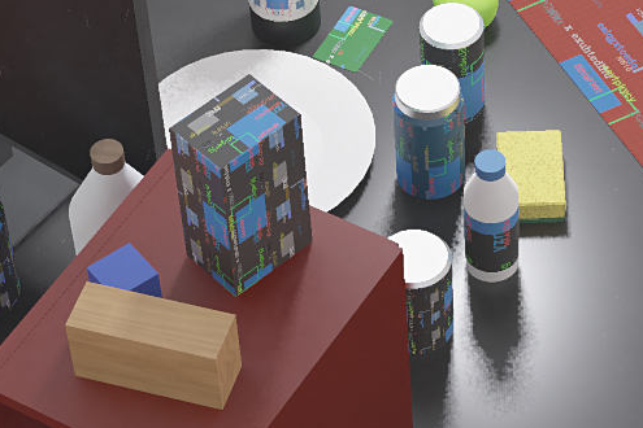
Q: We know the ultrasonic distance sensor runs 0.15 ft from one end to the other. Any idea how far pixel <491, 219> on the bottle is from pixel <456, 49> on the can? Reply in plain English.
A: Around 0.7 ft.
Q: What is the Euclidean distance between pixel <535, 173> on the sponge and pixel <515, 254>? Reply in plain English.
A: Roughly 0.4 ft in a straight line.
